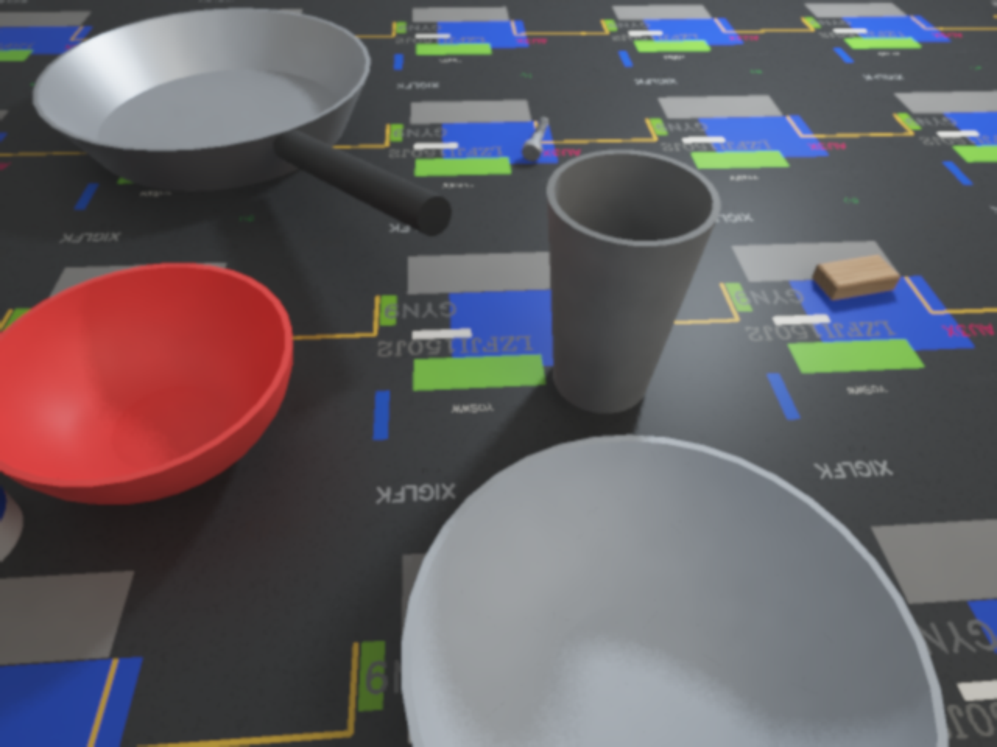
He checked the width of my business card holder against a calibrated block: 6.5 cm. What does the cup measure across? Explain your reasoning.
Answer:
Depth ≈ 31.0 cm
Edge pixels: (548, 251), (680, 305)
Span in the image = sqrt((680 - 548)^2 + (305 - 251)^2) = 143 px
Focal length ≈ 710 px
Physical span = depth * span in the image / focal length = 31.0 * 143 / 710 = 6.2 cm
